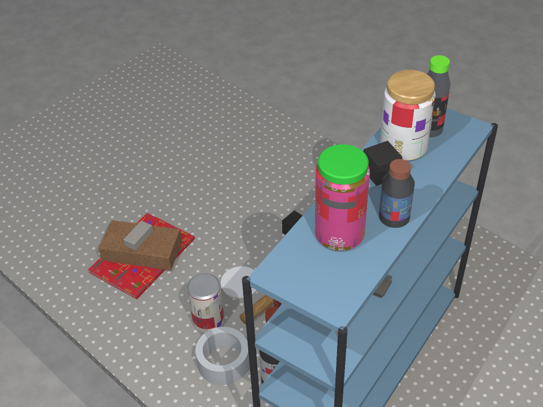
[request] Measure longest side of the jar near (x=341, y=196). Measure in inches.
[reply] approx. 6.3 inches
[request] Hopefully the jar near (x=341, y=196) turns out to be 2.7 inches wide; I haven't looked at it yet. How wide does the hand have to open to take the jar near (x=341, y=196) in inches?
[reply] approx. 2.8 inches
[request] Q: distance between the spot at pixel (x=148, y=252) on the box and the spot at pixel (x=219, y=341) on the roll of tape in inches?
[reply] approx. 10.6 inches
